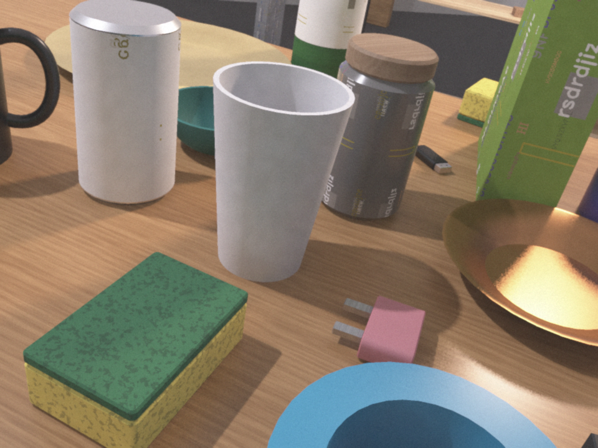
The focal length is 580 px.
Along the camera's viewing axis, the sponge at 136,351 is 246 mm out.
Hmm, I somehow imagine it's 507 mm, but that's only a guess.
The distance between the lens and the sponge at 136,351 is 246 mm.
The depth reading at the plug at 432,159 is 518 mm.
